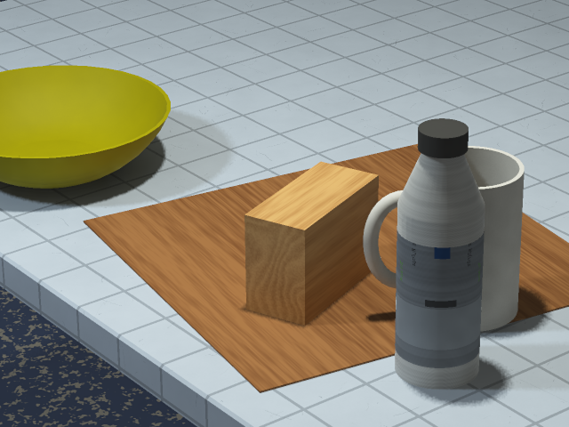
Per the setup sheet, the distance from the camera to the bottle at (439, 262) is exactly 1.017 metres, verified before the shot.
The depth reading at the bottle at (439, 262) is 1.017 metres.
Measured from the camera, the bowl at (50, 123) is 1.356 metres away.
